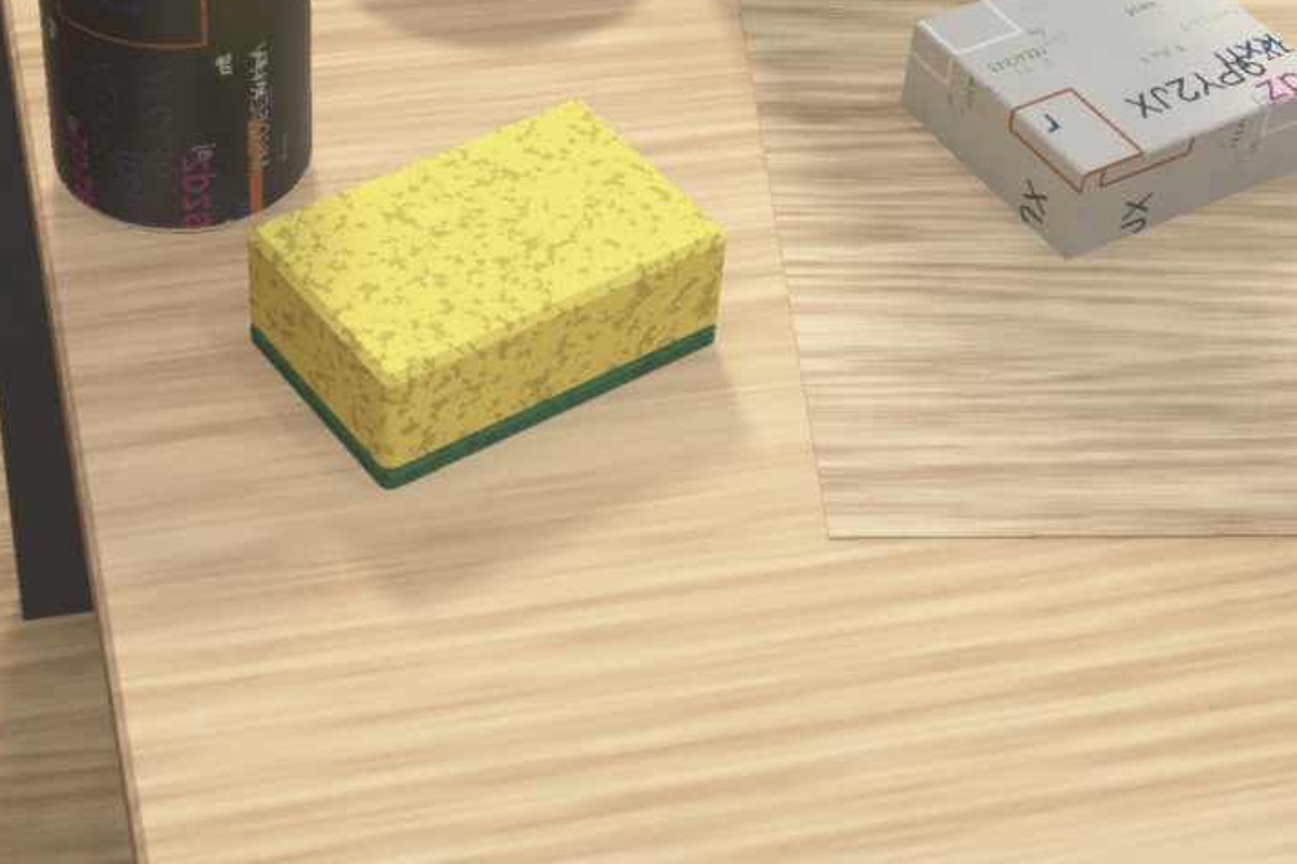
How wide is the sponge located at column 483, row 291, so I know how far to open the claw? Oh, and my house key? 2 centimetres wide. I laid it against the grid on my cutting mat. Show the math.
Distance from the camera ≈ 66.9 cm
Endpoints: (429, 157), (548, 418)
Size in the image = sqrt((548 - 429)^2 + (418 - 157)^2) = 287 px
Focal length ≈ 2830 px
True size = distance from the camera * size in the image / focal length = 66.9 * 287 / 2830 = 6.8 cm
